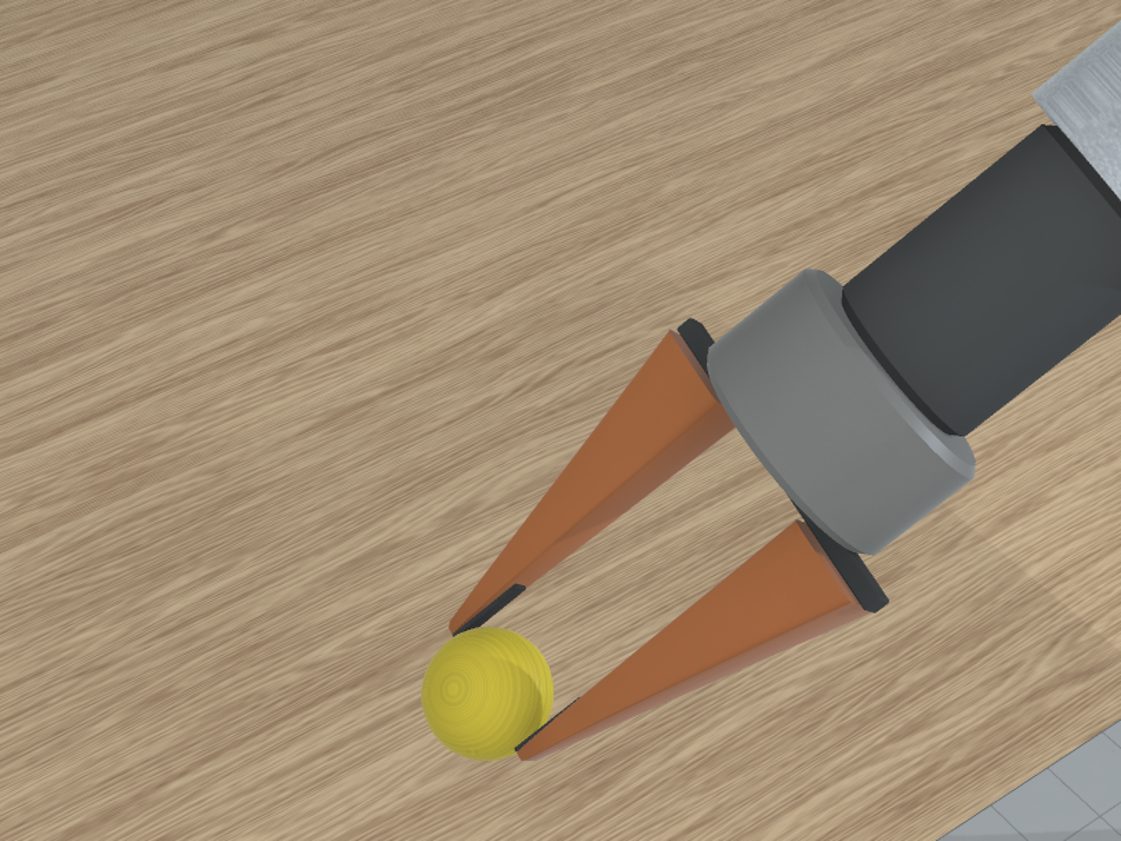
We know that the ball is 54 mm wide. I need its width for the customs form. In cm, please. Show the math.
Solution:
Actual size = 5.4 cm (your figure)
There's nothing to calculate: the width is 5.4 cm.
